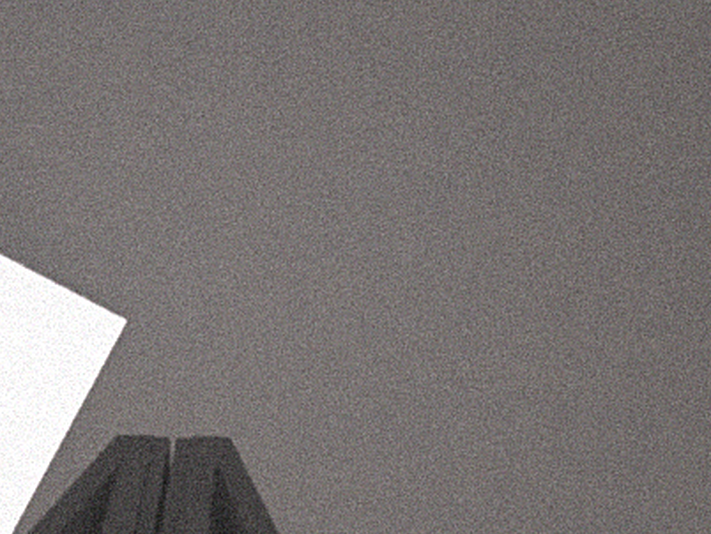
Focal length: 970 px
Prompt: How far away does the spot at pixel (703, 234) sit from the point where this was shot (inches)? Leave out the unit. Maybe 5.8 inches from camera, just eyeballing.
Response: 6.7

